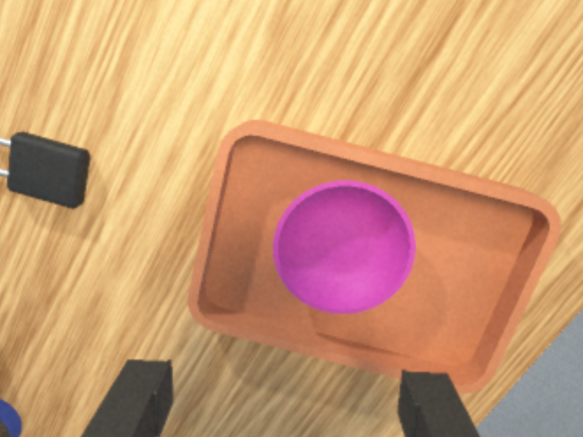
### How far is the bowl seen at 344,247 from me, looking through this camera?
11.7 inches

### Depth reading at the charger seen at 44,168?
11.2 inches

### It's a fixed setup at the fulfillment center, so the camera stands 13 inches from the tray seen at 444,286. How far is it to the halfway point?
6.5 inches

